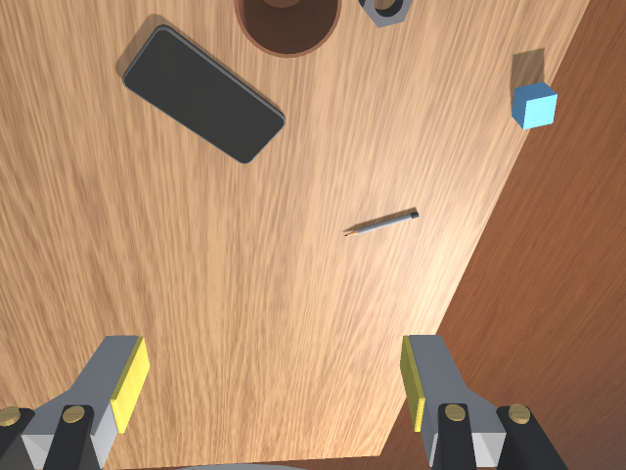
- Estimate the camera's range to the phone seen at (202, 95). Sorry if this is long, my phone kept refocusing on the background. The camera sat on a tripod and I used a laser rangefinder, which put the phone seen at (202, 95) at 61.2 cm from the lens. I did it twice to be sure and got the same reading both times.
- 61.2 cm
